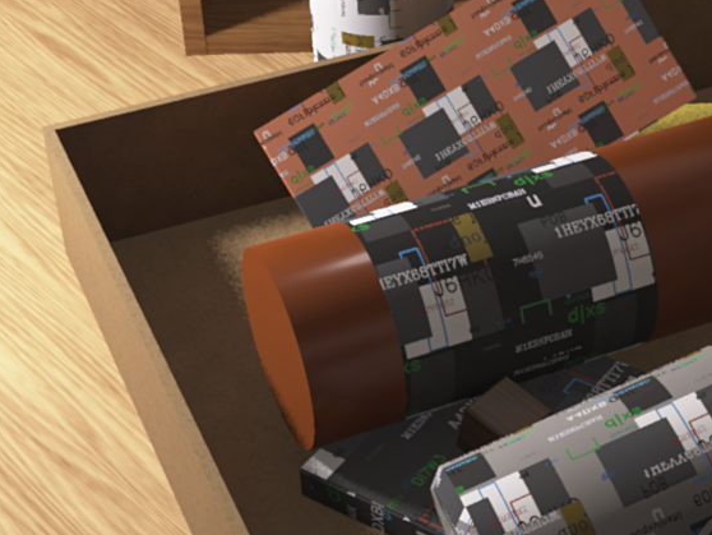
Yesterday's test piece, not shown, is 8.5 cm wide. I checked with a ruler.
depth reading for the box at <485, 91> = 85.3 cm
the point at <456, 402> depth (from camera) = 78.3 cm
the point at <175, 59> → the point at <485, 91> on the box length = 28.3 cm
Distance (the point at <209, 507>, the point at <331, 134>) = 21.4 cm
